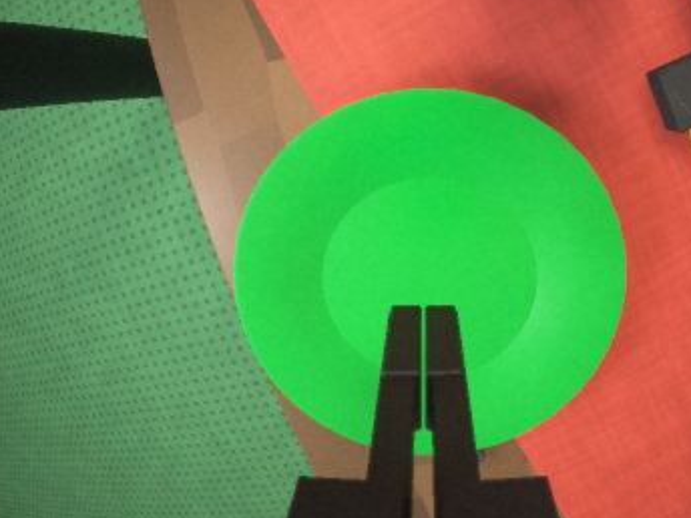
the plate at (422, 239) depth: 9 in.
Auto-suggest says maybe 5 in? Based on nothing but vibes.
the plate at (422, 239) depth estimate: 9 in.
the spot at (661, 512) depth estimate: 10 in.
